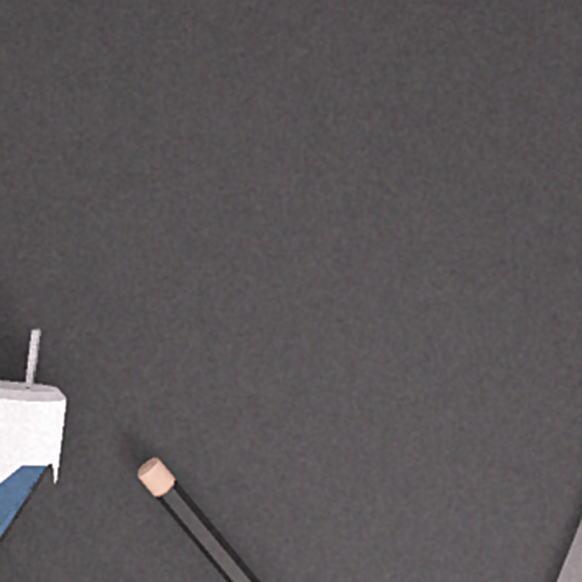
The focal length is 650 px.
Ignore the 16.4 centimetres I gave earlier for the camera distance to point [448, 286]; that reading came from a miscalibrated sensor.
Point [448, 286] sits 21.6 centimetres from the camera.
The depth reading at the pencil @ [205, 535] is 18.5 centimetres.
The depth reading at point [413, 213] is 21.3 centimetres.
